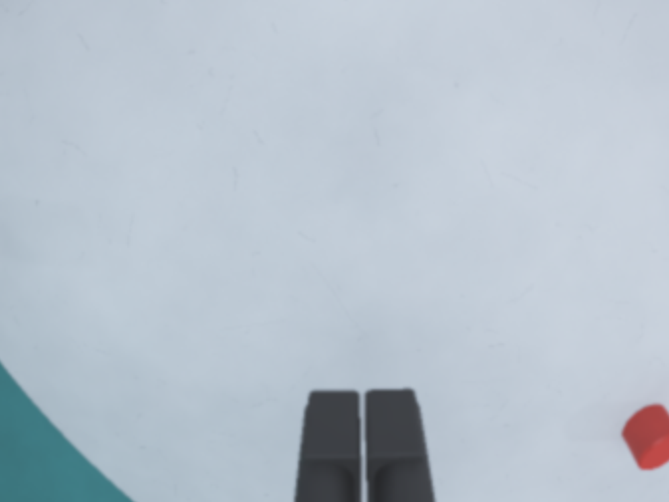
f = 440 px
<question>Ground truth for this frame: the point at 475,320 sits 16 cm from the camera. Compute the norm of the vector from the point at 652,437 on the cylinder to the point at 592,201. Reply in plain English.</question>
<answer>As the crow flies, the point at 652,437 on the cylinder to the point at 592,201 is 13.1 cm.</answer>
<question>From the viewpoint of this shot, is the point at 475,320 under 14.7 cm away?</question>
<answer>No.</answer>
